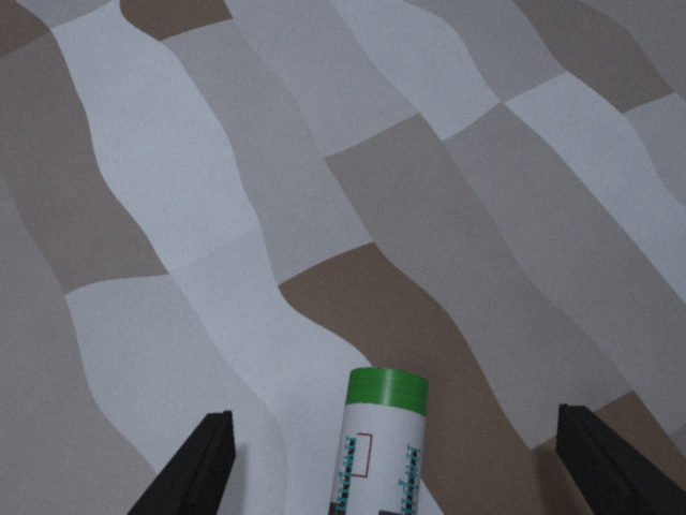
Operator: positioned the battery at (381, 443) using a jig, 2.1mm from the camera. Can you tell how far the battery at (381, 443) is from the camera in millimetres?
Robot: About 160mm, going by the photo. Is 2.1mm a typo?
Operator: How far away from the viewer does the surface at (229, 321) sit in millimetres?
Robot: approx. 200mm
